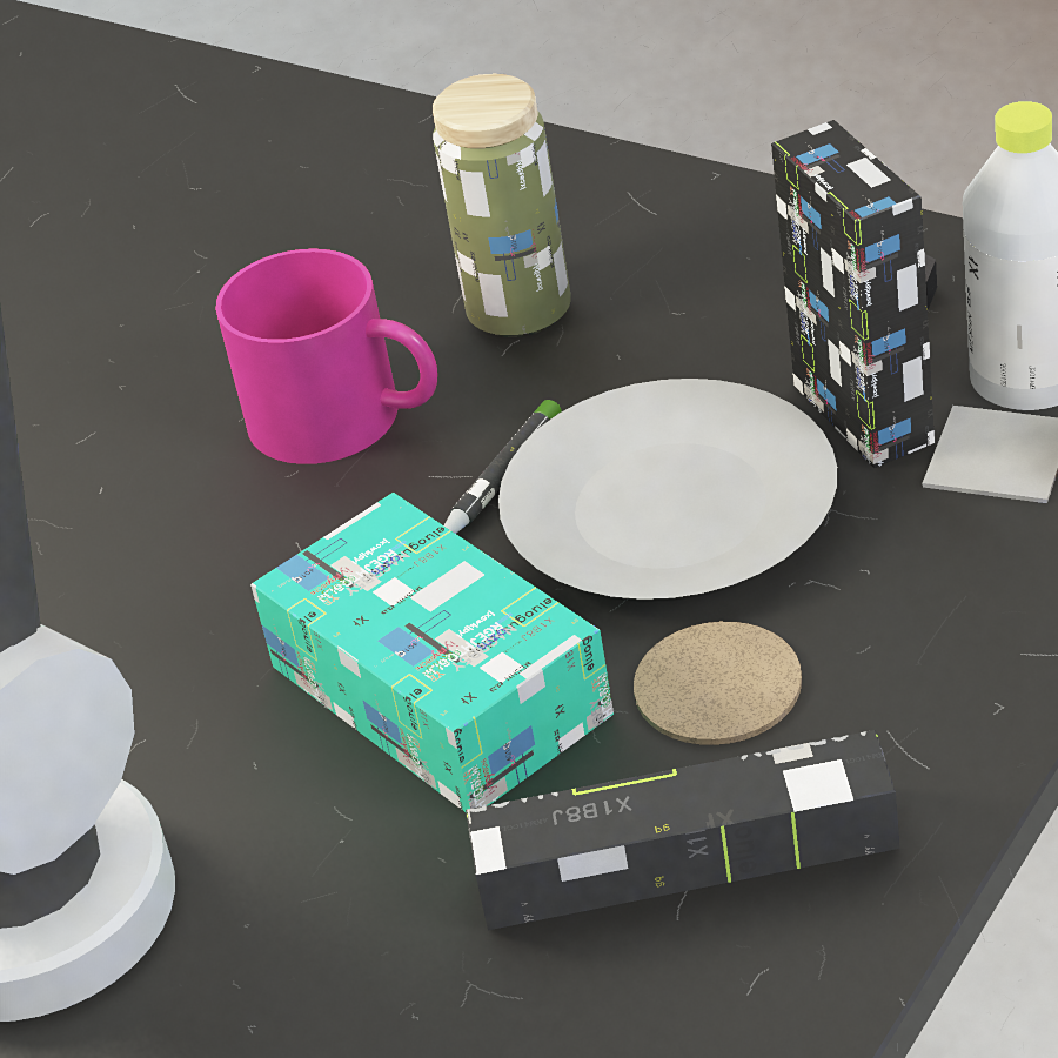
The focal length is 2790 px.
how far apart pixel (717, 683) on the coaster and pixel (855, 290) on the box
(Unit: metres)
~0.22 metres.

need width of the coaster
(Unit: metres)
~0.09 metres.

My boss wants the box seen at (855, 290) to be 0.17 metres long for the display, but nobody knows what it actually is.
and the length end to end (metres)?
~0.19 metres.

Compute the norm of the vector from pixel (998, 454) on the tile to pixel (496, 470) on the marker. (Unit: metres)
~0.28 metres.

